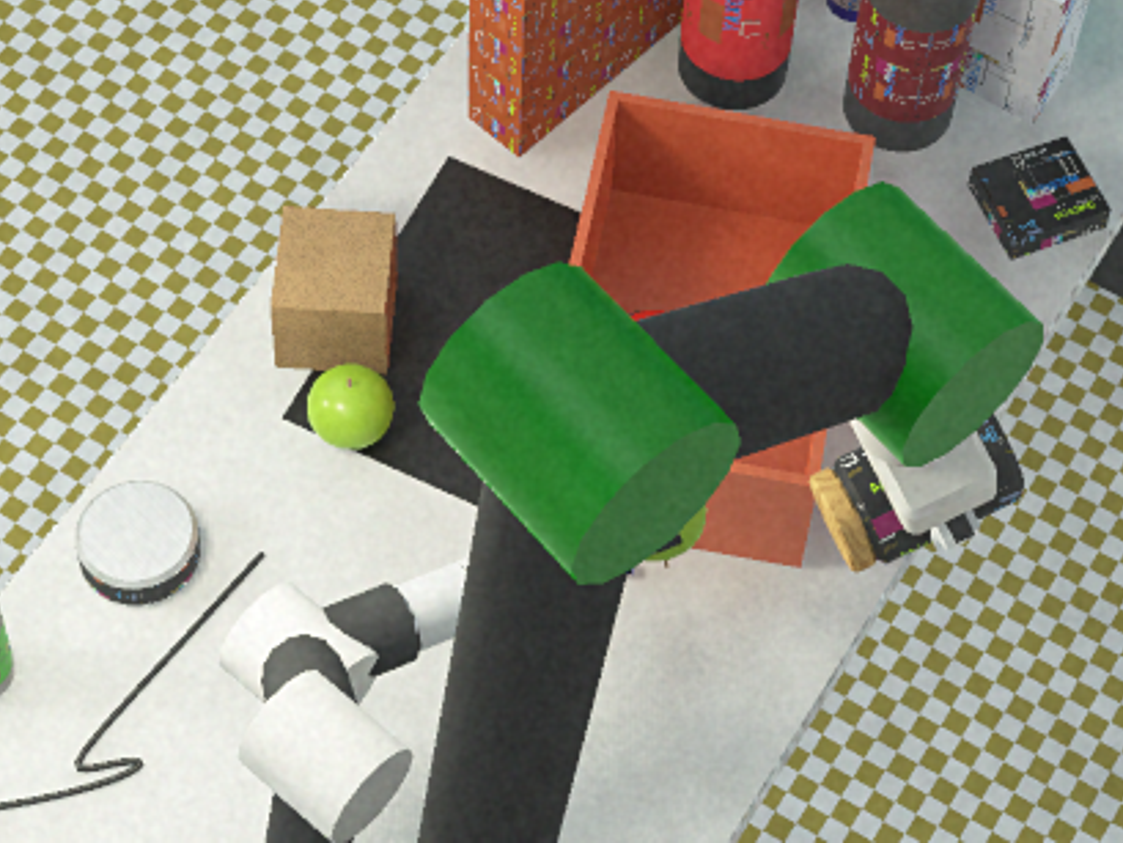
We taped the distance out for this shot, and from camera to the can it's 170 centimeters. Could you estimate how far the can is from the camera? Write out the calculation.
Depth = 170.0 cm (given)
No estimate is needed, so the answer is 170.0 cm.
